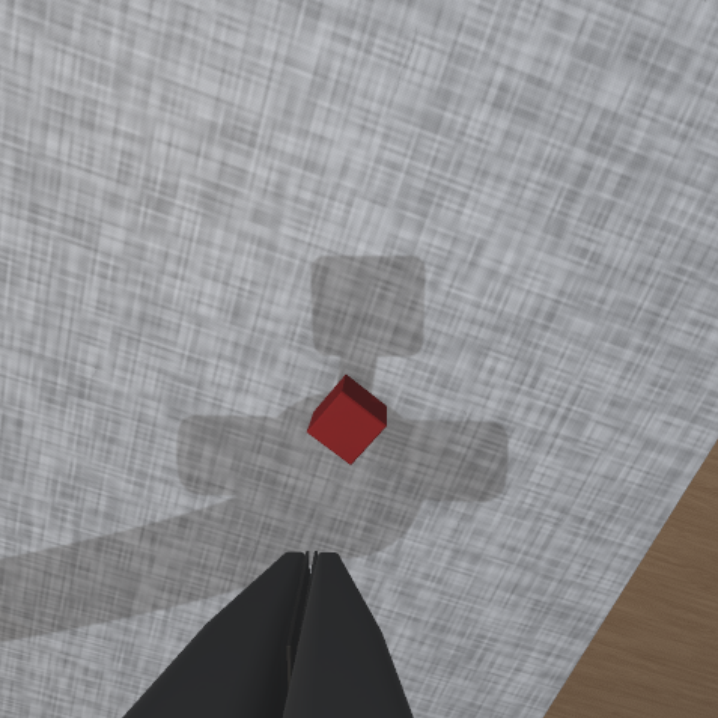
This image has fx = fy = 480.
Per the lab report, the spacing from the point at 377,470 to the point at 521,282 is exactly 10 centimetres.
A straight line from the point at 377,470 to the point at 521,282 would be 10 centimetres long.
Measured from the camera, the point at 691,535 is 127 centimetres away.
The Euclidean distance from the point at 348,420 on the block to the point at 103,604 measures 17 centimetres.
